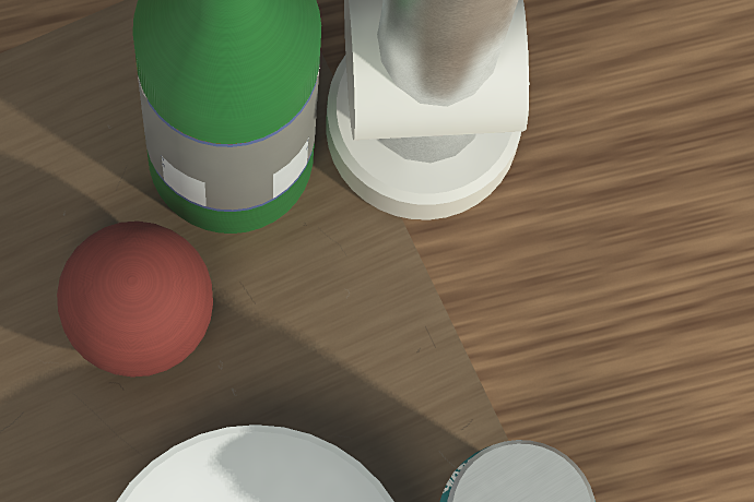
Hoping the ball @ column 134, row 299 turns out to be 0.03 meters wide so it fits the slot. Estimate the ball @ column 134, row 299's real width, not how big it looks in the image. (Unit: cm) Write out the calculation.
Distance from the camera: about 139.2 cm
Endpoints: (57, 299), (212, 299)
Size in pixels = 212 - 57 = 155 px
Focal length: about 3190 px
True size = distance from the camera * size in pixels / focal length = 139.2 * 155 / 3190 = 6.8 cm
